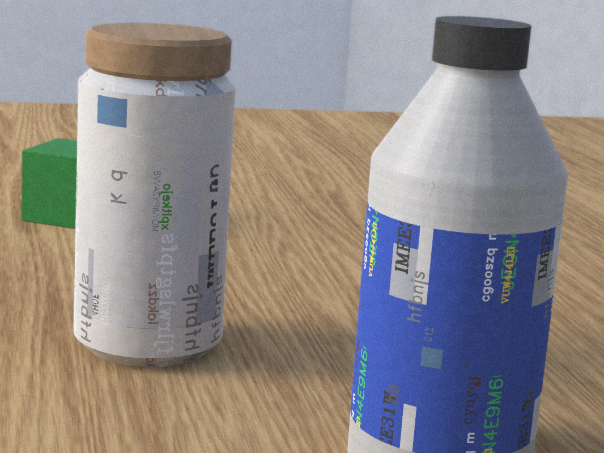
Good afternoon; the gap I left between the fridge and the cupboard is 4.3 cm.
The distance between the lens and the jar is 48.3 cm.
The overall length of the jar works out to 13.4 cm.
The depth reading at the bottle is 39.3 cm.
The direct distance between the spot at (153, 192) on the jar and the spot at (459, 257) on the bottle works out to 13.9 cm.
